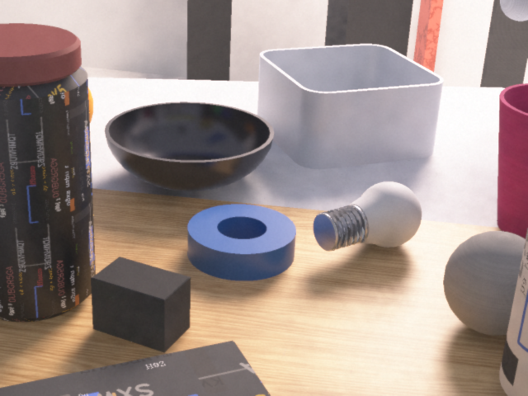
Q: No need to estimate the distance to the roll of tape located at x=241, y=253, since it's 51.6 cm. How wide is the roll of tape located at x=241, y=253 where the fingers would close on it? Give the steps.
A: Depth: about 51.6 cm (given)
Endpoints: (187, 242), (294, 242)
Span in the image = 294 - 187 = 107 px
Focal length: about 880 px
Physical span = depth * span in the image / focal length = 51.6 * 107 / 880 = 6.3 cm
